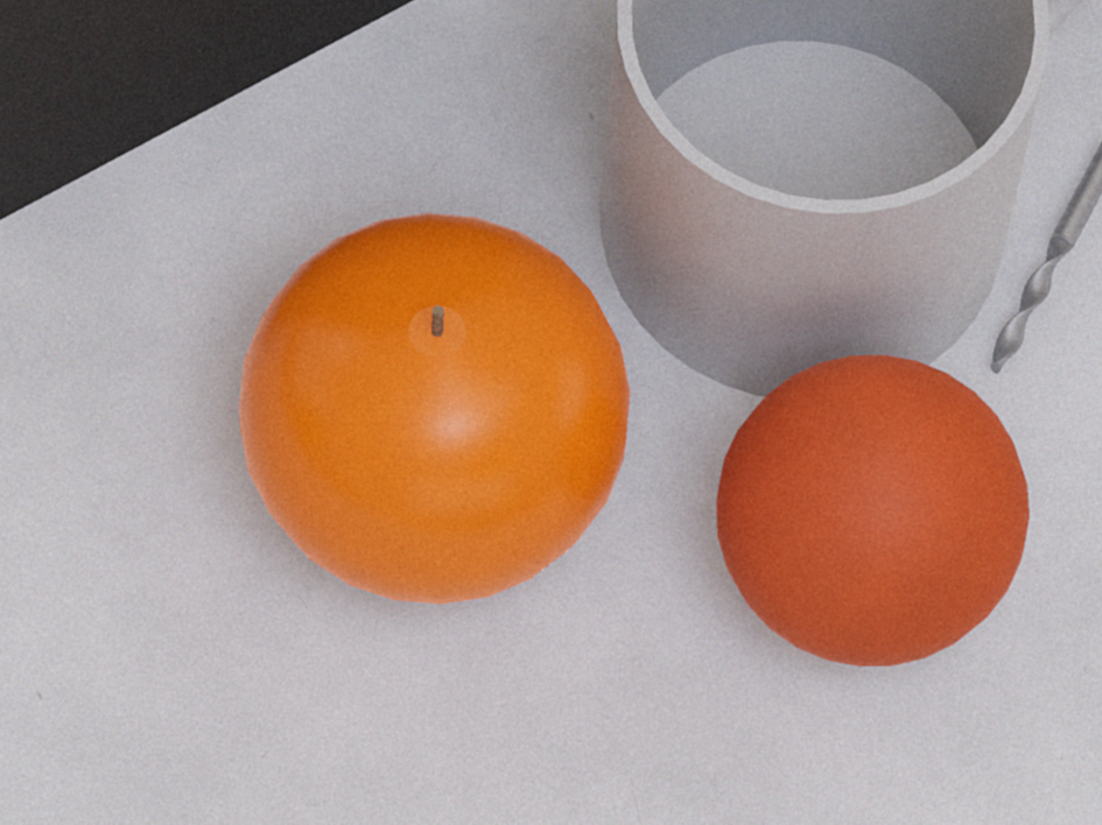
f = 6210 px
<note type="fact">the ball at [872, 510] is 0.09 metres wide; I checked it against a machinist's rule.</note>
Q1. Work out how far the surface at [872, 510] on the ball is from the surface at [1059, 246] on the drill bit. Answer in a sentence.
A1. It comes to 0.16 metres.

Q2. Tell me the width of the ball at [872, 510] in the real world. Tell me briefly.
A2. 0.09 metres, going by the figure you gave.

